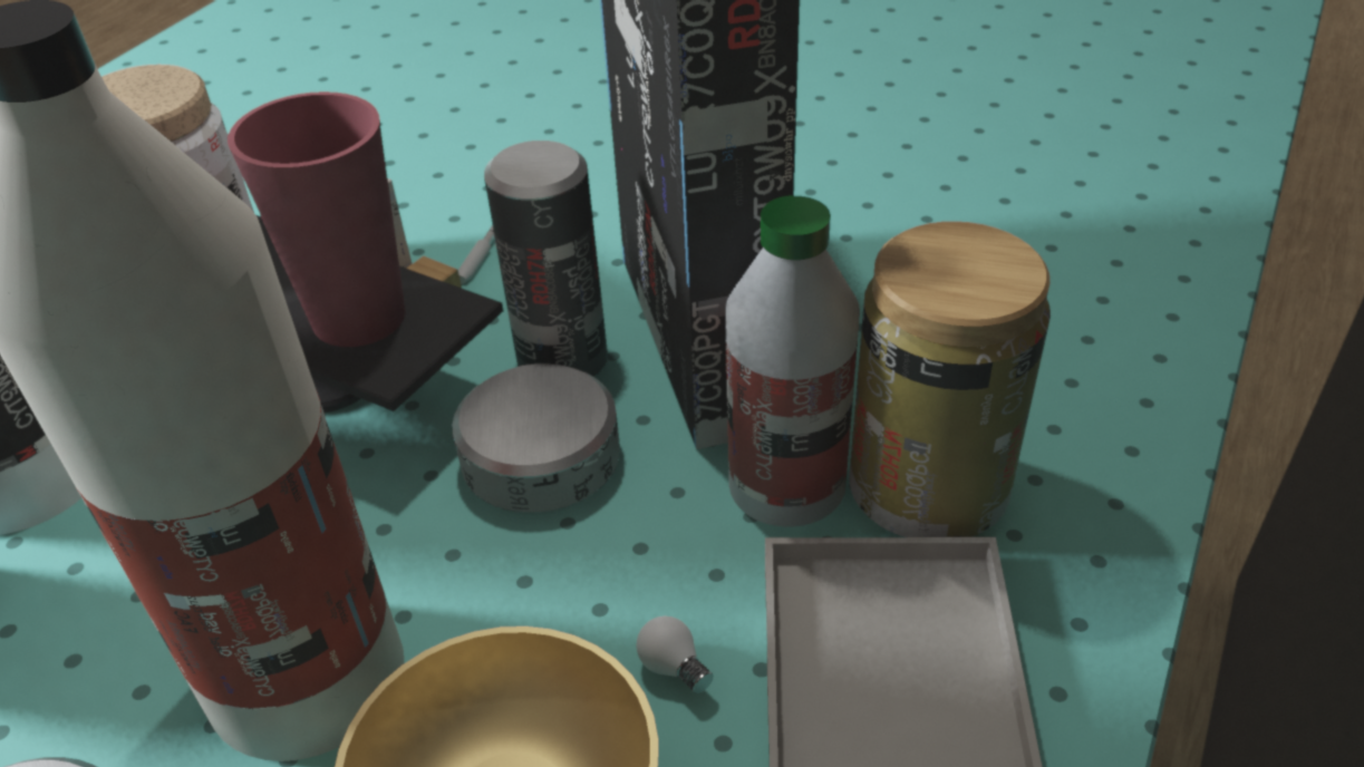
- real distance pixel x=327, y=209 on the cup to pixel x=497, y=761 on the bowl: 26.2 cm
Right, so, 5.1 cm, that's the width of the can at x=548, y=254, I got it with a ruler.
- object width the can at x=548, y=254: 5.1 cm
